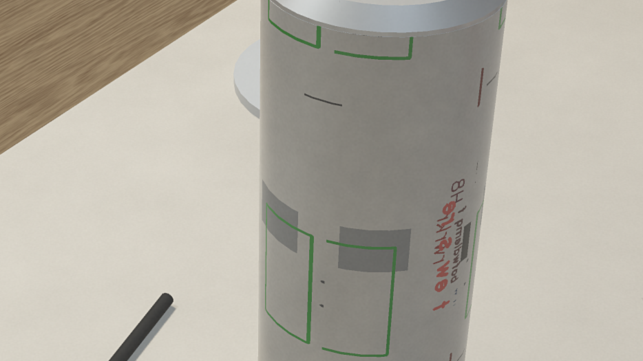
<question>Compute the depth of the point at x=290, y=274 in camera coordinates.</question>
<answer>approximately 303 millimeters</answer>
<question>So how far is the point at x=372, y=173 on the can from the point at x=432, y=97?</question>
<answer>approximately 21 millimeters</answer>
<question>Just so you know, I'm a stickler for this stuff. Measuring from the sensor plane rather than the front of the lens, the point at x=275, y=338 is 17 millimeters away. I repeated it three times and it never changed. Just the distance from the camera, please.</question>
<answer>Roughly 319 millimeters. The 17 millimeters figure must have the wrong number or unit.</answer>
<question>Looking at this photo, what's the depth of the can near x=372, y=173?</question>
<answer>approximately 280 millimeters</answer>
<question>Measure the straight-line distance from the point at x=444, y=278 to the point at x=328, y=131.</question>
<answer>approximately 49 millimeters</answer>
